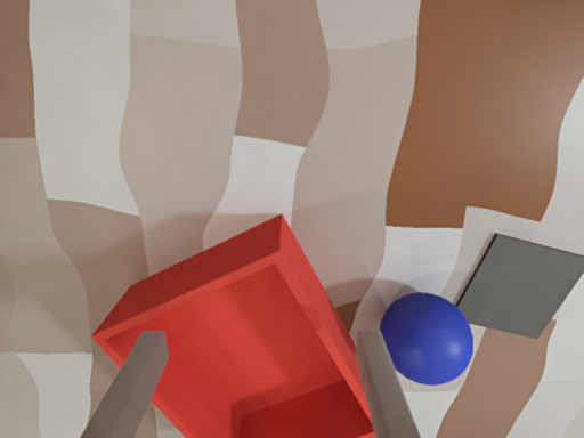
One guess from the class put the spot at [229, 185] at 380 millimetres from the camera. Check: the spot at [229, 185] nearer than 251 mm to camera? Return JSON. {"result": true}
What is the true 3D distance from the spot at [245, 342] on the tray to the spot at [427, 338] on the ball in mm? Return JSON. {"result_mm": 112}
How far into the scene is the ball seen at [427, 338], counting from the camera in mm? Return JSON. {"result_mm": 167}
